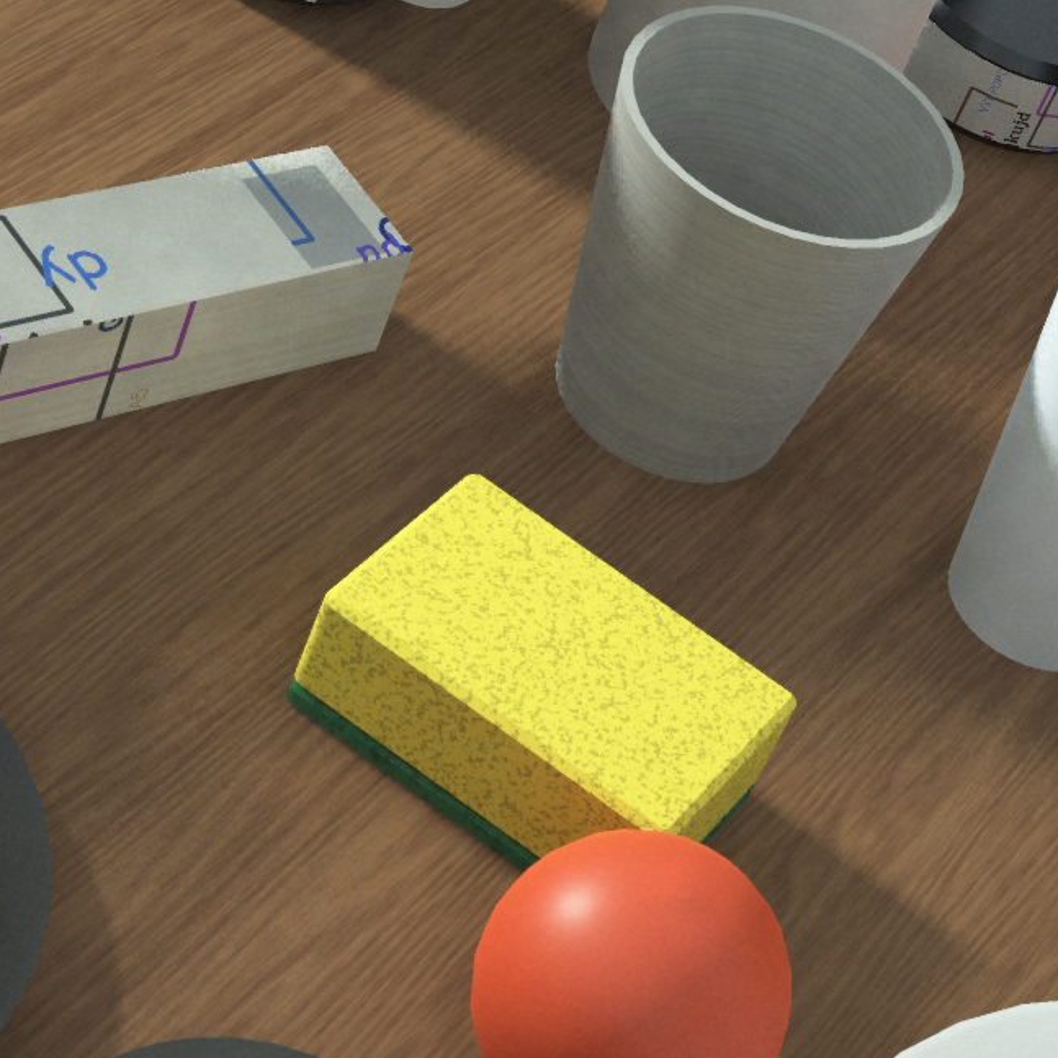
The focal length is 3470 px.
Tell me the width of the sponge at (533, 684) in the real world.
0.069 m
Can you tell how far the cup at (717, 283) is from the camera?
0.844 m
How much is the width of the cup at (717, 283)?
0.08 m
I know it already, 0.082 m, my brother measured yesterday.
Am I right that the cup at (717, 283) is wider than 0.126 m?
no
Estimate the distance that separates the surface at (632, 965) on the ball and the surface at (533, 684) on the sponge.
0.101 m
